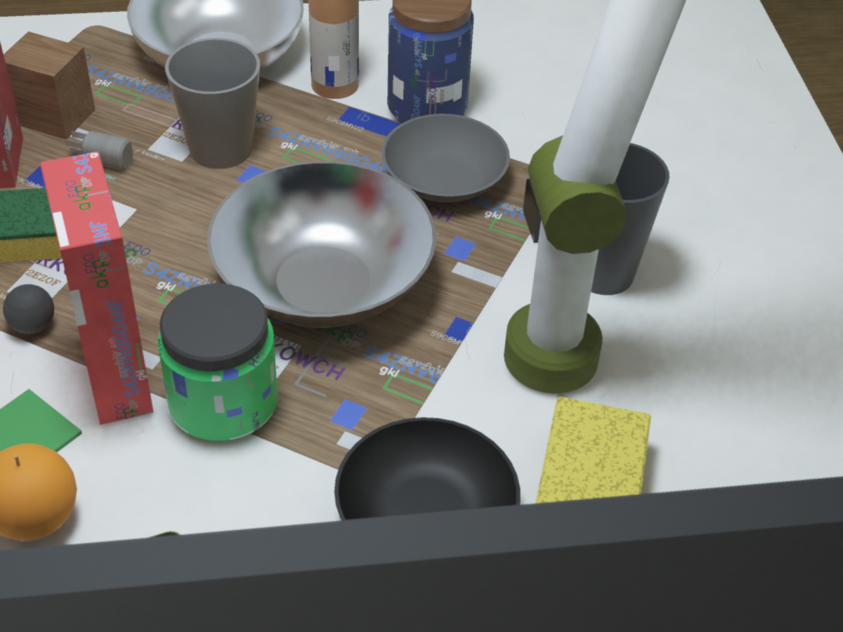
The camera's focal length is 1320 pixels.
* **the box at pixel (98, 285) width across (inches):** 1.6
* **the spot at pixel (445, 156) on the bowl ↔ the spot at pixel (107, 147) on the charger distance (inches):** 12.1
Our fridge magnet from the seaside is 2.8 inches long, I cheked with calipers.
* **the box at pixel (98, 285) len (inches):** 8.1
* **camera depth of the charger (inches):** 46.9
